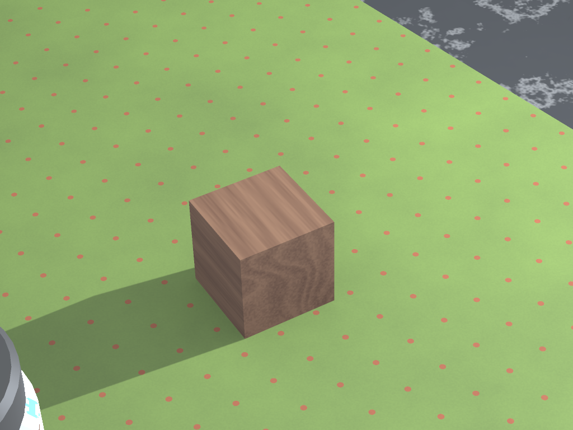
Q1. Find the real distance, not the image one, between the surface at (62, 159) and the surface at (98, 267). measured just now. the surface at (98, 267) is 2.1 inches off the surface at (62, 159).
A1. You said it's 2.1 inches.

